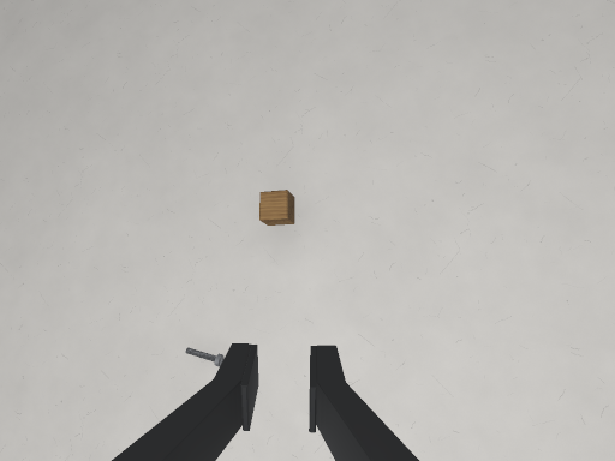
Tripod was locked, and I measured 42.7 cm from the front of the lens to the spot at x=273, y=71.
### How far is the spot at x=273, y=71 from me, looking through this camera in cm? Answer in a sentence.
That's 42.7 cm.

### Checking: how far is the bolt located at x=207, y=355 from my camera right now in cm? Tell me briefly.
37.1 cm from the camera.

